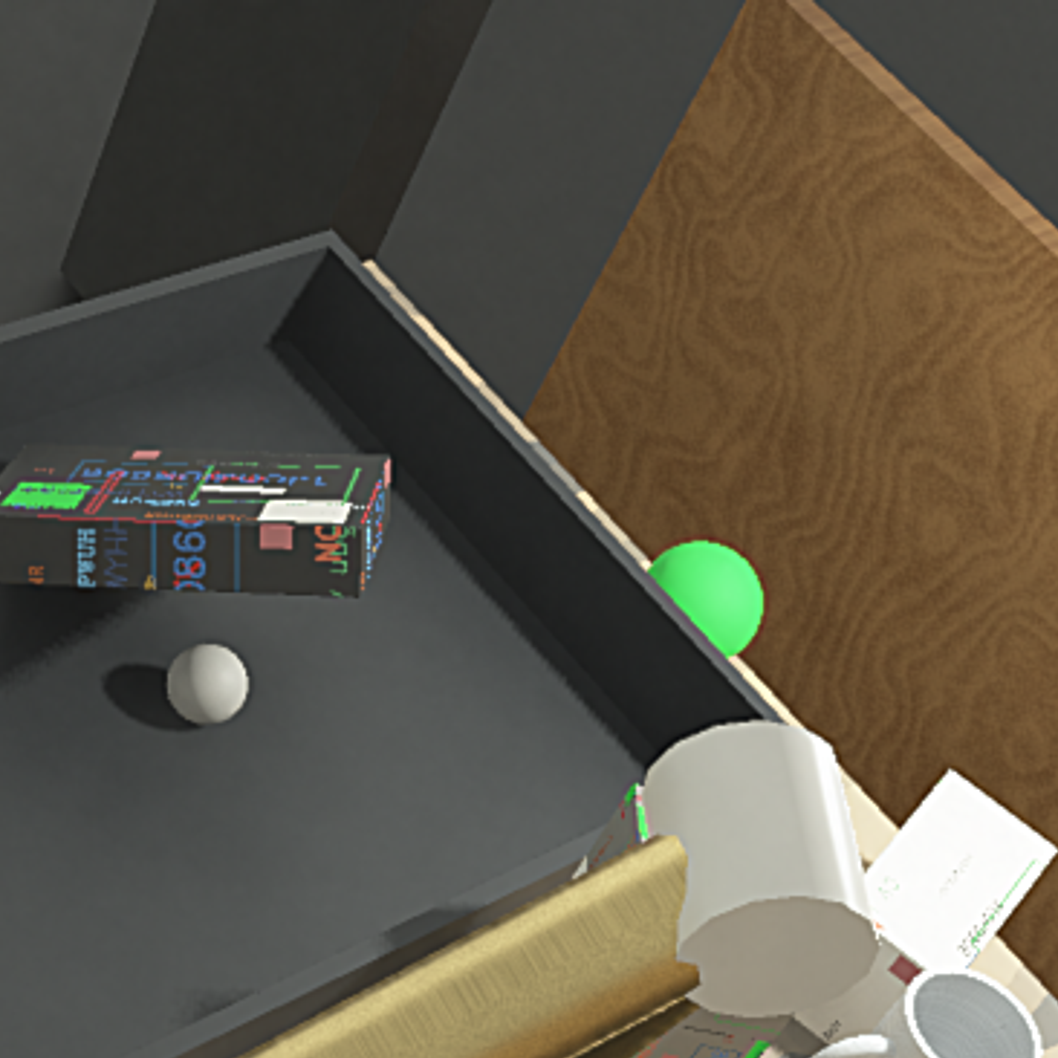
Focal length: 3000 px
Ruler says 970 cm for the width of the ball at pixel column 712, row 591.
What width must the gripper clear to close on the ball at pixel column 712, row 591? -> It looks closer to 6 cm, so I'd double-check that 970 cm.
